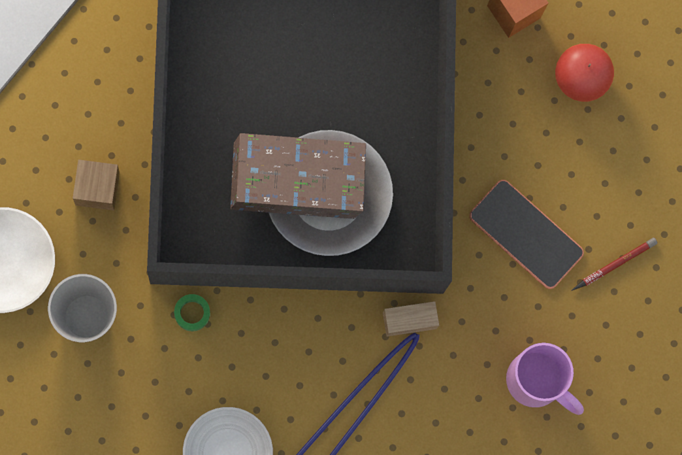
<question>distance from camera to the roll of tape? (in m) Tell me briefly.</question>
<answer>3.01 metres.</answer>
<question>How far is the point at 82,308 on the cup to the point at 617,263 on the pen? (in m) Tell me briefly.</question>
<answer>That's roughly 0.73 metres.</answer>
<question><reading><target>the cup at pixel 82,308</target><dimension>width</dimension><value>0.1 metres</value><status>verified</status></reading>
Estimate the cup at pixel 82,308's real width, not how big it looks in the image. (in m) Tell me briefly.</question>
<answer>It's 0.1 metres.</answer>
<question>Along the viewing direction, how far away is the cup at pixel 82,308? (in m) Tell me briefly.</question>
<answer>3.26 metres from the camera.</answer>
